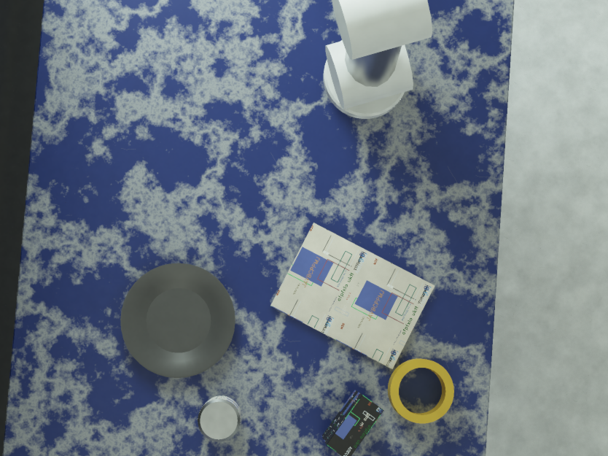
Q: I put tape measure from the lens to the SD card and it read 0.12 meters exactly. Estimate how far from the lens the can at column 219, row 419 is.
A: 2.18 meters
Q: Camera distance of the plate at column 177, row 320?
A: 2.31 meters
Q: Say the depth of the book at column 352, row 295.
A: 2.32 meters
